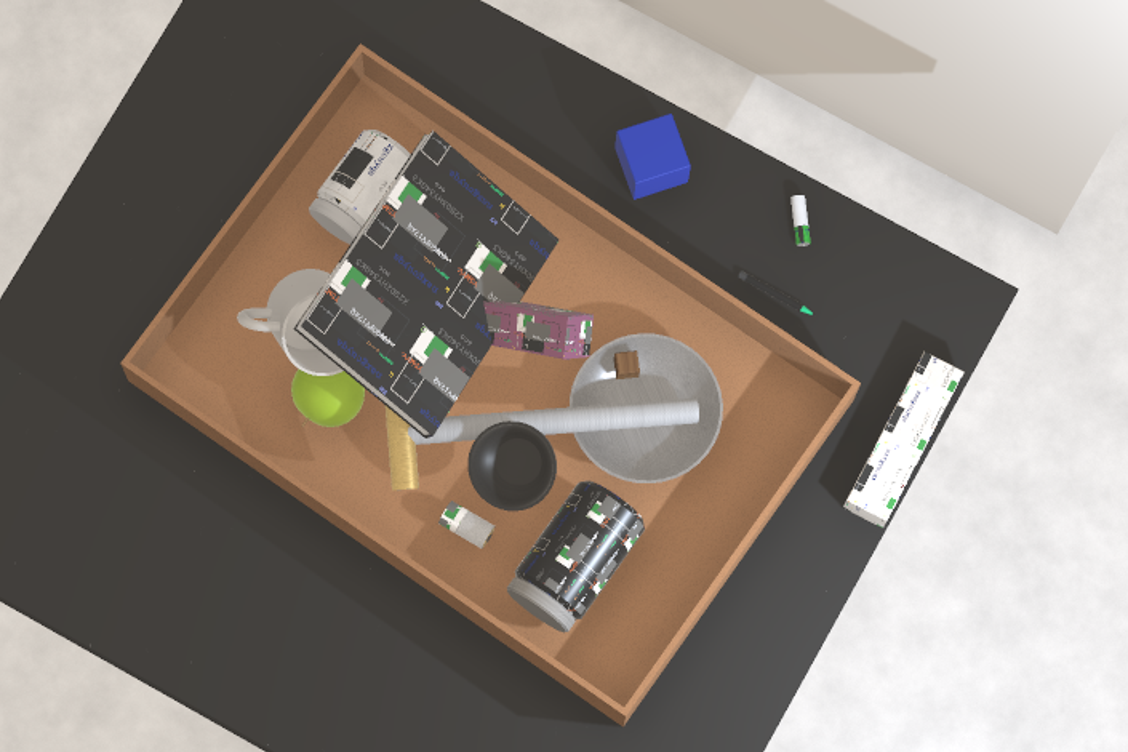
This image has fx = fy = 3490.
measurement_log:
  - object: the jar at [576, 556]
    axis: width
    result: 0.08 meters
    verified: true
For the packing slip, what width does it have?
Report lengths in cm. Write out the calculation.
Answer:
Real size: about 8.0 cm (your figure)
No estimate is needed, so the answer is 8.0 cm.
